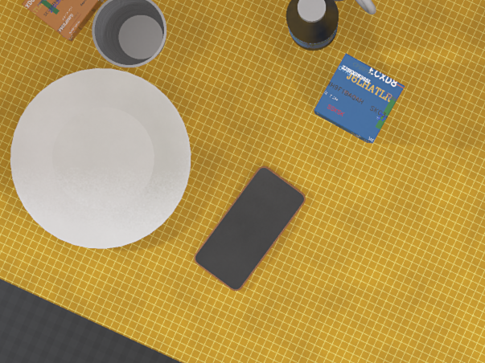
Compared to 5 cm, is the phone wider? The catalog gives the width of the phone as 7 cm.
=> Yes
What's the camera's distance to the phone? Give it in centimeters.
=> The camera is 153 cm from the phone.
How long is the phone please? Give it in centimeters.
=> It's 14 cm long.
